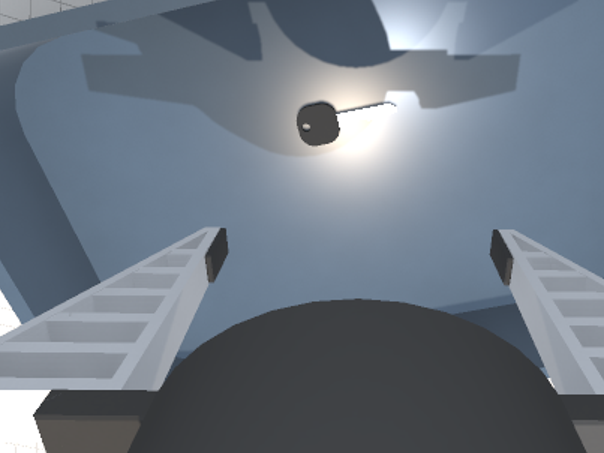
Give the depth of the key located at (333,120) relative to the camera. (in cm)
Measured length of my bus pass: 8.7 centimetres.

22.6 centimetres.

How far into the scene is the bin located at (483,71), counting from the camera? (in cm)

21.1 centimetres.

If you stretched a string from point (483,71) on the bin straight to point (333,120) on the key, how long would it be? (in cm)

7.2 centimetres.

